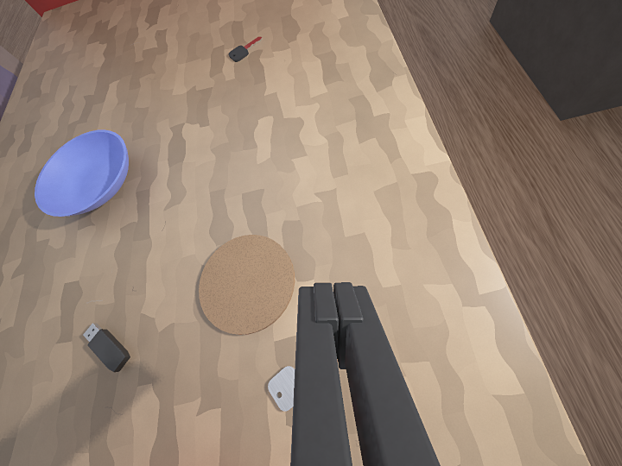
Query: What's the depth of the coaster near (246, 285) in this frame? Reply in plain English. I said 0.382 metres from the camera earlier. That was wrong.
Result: The distance between the lens and the coaster near (246, 285) is 0.227 metres.
